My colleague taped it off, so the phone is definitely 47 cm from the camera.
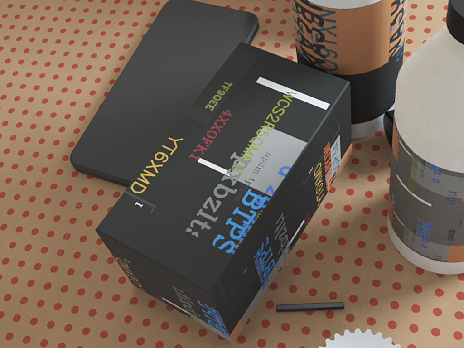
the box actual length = 15 cm
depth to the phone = 47 cm
